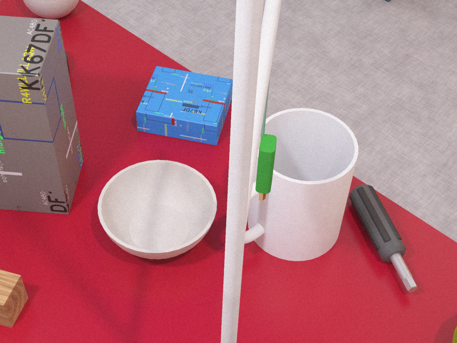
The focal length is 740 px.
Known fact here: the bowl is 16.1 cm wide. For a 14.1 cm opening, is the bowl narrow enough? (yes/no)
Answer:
No.
